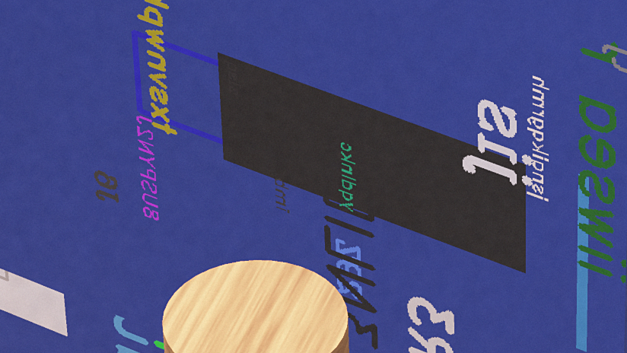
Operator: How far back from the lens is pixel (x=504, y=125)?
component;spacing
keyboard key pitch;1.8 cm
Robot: ~80.5 cm
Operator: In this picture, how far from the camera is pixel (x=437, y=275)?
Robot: ~84.1 cm
